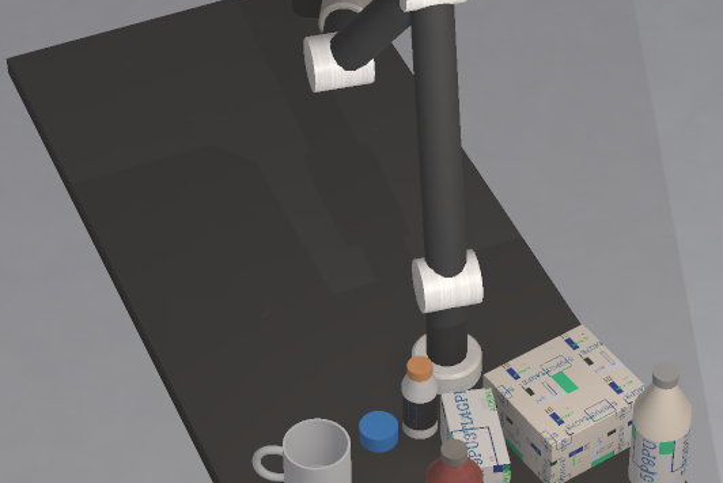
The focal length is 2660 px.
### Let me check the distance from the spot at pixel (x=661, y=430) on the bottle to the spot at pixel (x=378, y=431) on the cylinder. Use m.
They're about 0.36 m apart.

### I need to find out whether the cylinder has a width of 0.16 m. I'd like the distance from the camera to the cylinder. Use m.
About 3.16 m.

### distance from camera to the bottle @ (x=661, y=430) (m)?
Depth: 3 m.

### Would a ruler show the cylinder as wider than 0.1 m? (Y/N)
N.

